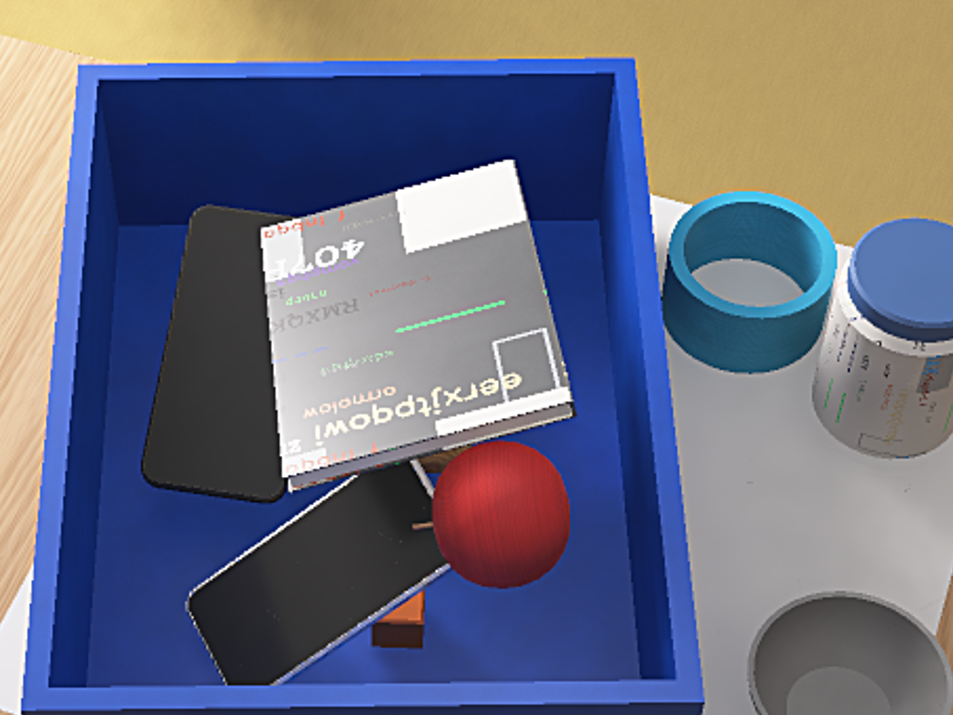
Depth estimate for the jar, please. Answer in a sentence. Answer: It's roughly 1.14 m from the lens.
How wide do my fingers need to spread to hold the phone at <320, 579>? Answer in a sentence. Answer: My estimate is 0.07 m.
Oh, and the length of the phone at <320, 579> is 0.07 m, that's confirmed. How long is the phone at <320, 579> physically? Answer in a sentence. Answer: It's 0.07 m.
